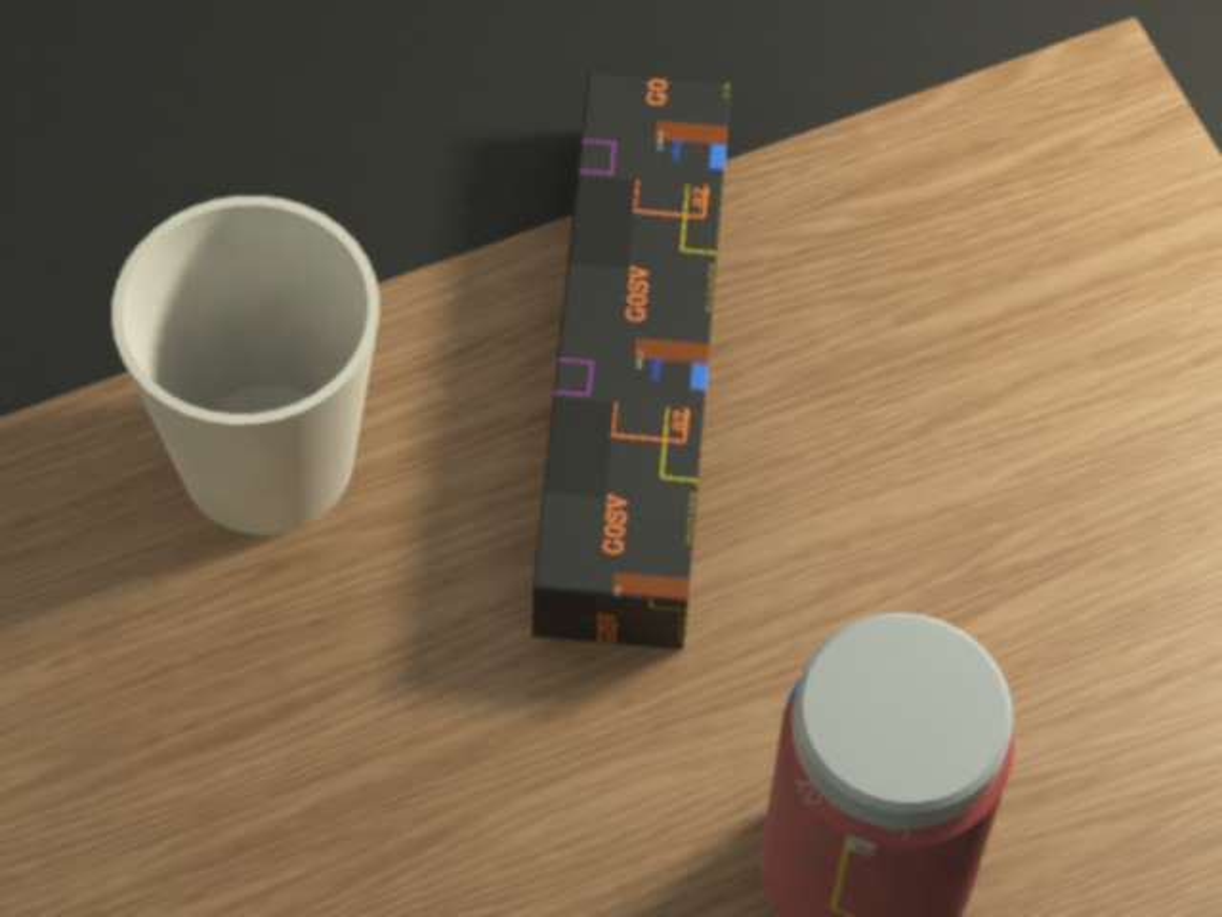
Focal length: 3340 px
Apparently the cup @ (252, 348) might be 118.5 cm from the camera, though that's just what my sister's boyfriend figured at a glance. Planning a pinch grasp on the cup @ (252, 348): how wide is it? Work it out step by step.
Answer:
Depth ≈ 96.1 cm
Edge pixels: (151, 413), (376, 303)
Size in pixels = √((376 − 151)² + (413 − 303)²) = 250 px
Actual size = depth × size in pixels ÷ focal length = 96.1 × 250 ÷ 3340 = 7.2 cm
